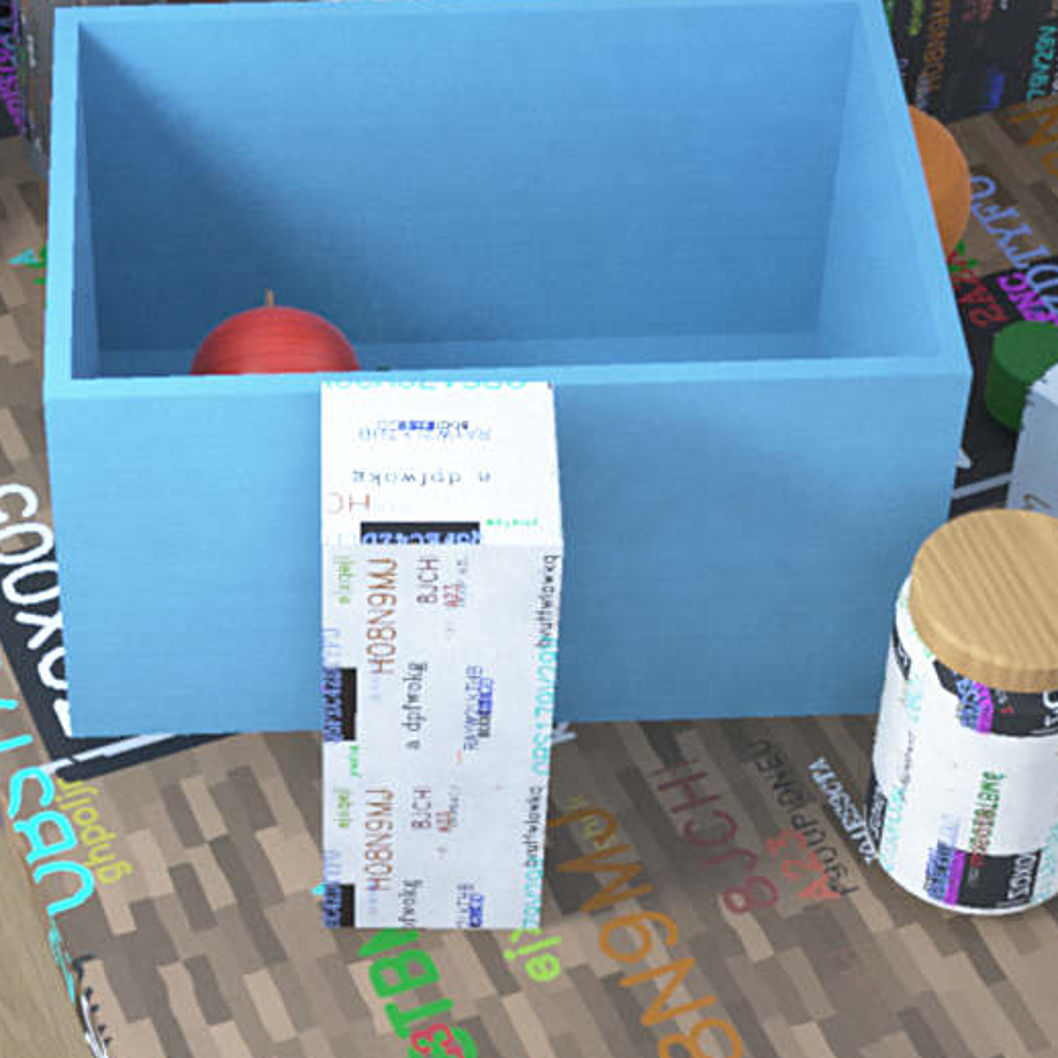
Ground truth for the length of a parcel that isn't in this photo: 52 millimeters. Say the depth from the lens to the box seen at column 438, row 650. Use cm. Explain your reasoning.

Real span ≈ 7.1 cm
Edge pixels: (323, 655), (554, 655)
Apparent span = 554 - 323 = 231 px
Focal length ≈ 3540 px
Distance from the camera = focal length × real span / apparent span = 3540 × 7.1 / 231 = 108.8 cm
